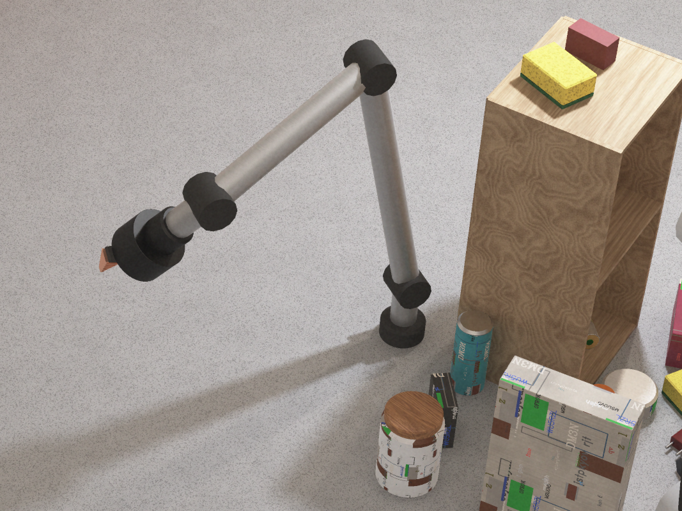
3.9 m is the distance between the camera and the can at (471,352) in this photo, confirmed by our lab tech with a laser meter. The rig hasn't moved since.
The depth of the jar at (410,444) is 3.68 m.
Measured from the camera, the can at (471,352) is 3.9 m away.
